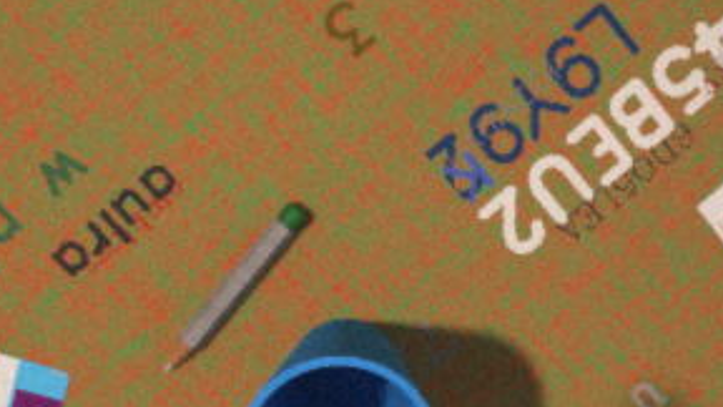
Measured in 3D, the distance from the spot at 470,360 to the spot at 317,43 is 0.147 m.
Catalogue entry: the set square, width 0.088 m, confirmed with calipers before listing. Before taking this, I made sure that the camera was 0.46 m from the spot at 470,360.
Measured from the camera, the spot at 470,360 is 0.46 m away.
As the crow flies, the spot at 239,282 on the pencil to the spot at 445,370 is 0.095 m.
